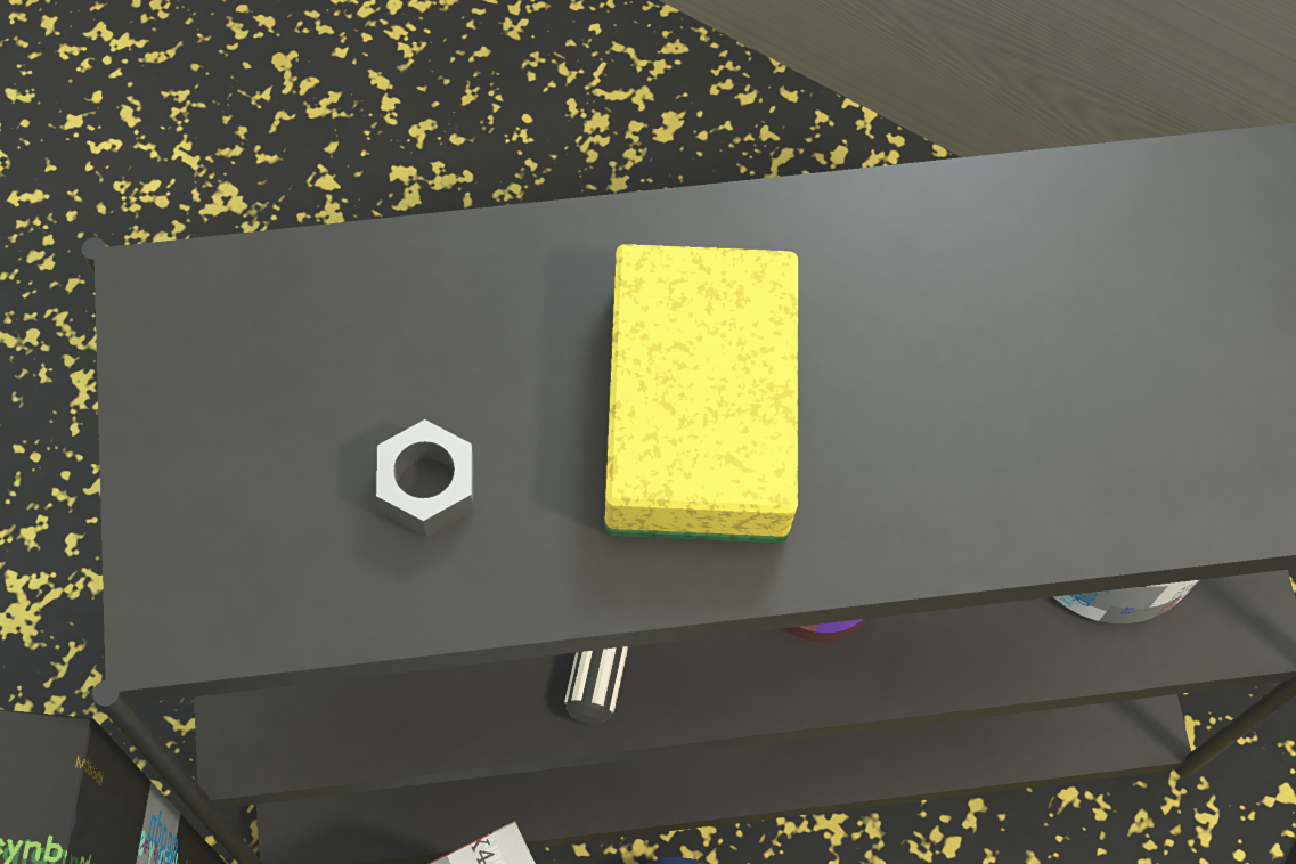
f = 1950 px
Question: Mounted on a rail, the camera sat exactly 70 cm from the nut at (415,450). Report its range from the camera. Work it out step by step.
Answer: Depth = 70.0 cm (from the question)
So the depth is 70.0 cm.
